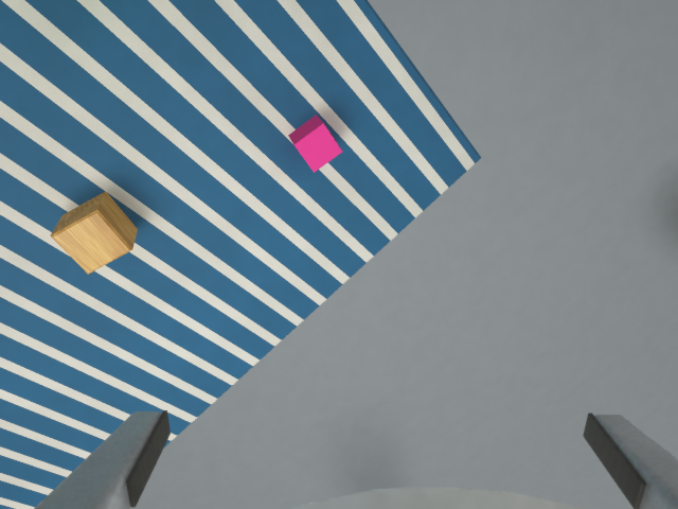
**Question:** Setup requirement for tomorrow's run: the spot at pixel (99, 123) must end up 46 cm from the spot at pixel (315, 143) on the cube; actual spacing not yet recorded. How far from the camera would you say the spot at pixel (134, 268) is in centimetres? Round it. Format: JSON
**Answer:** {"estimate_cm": 34}

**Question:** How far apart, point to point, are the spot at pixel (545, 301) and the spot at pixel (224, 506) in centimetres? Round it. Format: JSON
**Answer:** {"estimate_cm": 154}

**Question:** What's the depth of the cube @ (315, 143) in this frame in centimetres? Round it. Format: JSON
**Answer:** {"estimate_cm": 30}

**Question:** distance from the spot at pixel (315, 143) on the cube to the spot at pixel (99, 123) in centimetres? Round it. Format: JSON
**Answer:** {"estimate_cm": 13}

